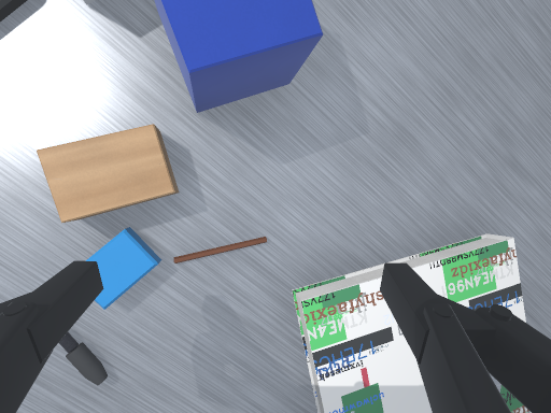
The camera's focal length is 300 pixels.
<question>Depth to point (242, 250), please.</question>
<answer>165 millimetres</answer>
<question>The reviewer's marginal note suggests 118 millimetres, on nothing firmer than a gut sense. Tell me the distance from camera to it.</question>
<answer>165 millimetres</answer>
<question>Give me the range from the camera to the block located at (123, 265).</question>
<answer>142 millimetres</answer>
